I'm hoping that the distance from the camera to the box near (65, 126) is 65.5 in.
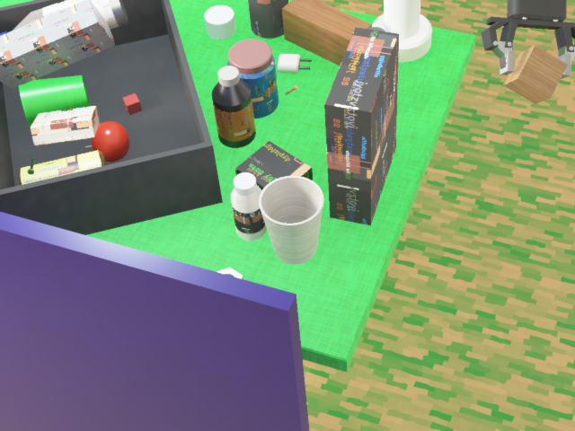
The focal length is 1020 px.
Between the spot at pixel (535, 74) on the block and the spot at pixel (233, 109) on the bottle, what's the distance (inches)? 21.5
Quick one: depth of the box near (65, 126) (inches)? 57
